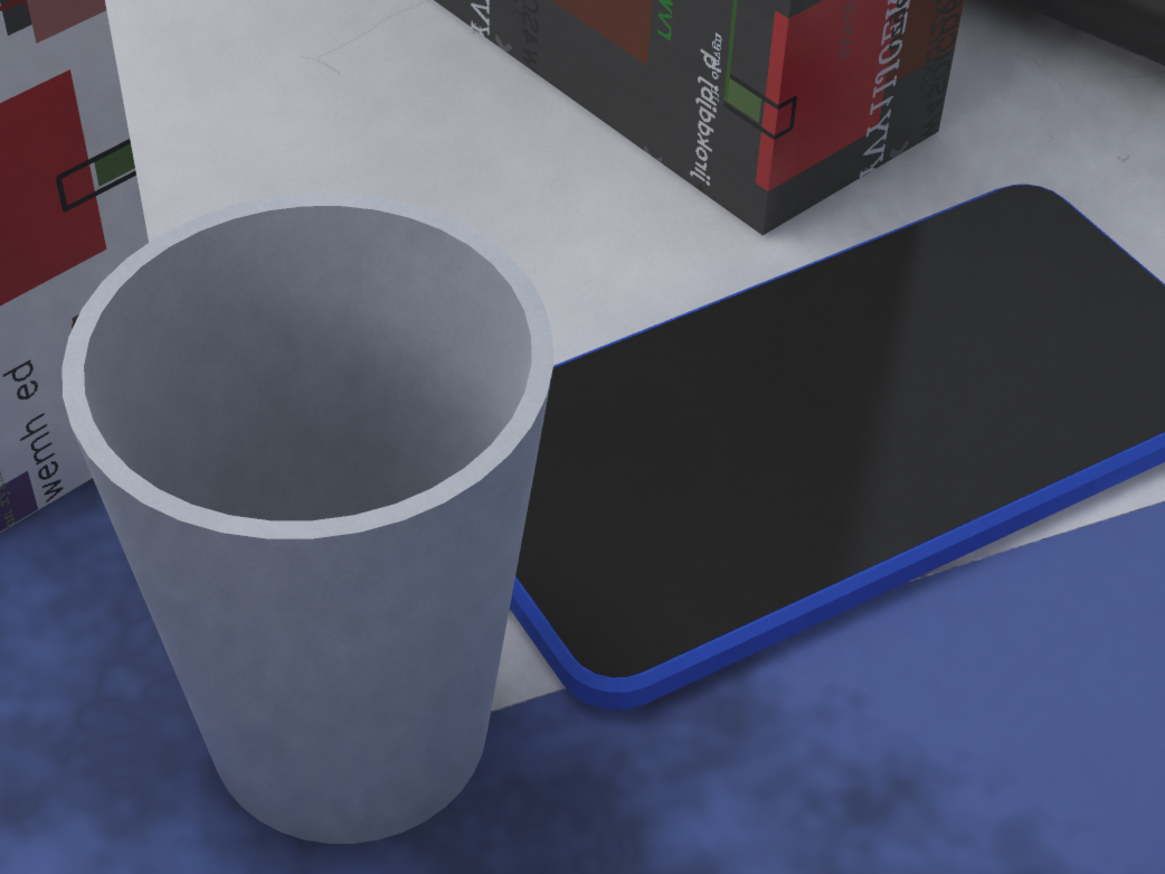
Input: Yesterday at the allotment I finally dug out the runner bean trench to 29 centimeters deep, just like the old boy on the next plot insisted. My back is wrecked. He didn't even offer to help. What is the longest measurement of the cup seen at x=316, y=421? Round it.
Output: 10 centimeters.
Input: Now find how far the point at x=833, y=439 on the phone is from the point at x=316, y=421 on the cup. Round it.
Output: 10 centimeters.
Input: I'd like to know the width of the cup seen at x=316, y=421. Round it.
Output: 6 centimeters.
